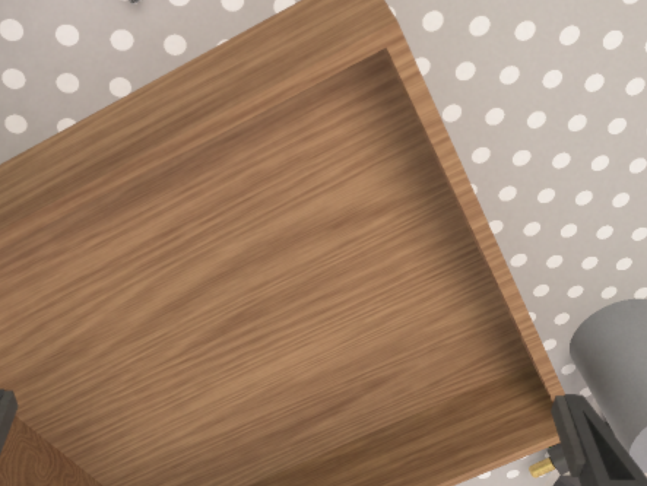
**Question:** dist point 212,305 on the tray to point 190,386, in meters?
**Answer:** 0.039 m

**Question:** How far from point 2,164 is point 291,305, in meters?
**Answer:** 0.103 m

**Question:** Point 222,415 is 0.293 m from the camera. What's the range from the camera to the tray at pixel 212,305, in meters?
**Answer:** 0.258 m

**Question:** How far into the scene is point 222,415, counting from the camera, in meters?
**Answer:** 0.293 m

